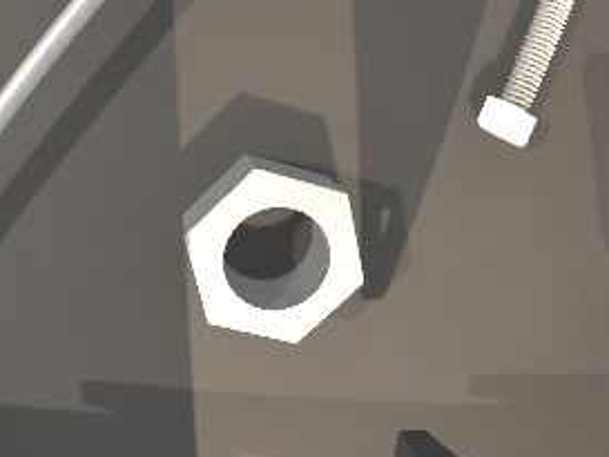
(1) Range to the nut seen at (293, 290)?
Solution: Close to 106 millimeters.
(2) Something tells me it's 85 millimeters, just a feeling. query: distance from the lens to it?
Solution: It's 106 millimeters away.
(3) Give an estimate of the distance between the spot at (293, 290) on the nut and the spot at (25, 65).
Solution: Estimated: 56 millimeters.
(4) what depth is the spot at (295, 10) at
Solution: Estimated at 101 millimeters.
